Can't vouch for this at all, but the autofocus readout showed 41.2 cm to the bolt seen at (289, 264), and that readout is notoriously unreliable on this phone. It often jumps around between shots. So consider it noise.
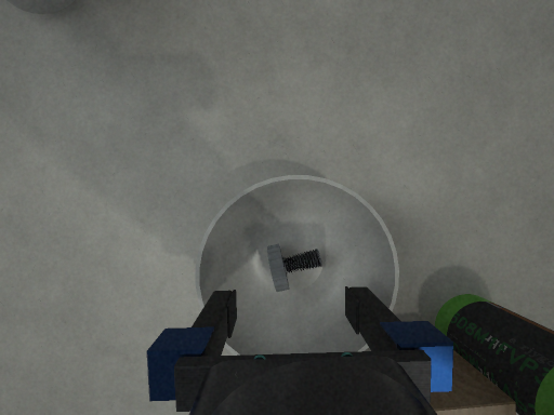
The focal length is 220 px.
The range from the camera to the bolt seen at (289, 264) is 17.6 cm.
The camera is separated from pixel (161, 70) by 19.9 cm.
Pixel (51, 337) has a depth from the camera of 20.7 cm.
